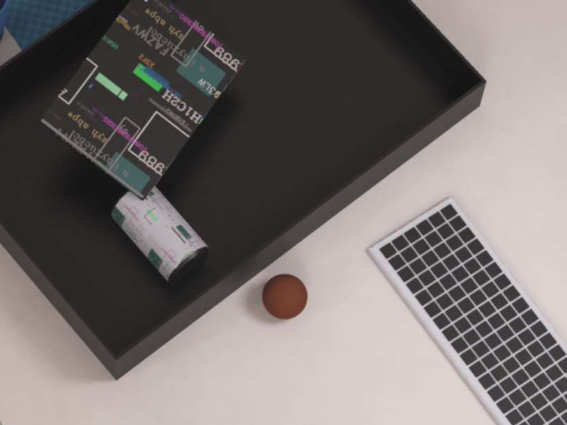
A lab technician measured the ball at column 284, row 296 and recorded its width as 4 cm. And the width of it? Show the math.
True span = 4.0 cm (from the question)
So the width is 4.0 cm.
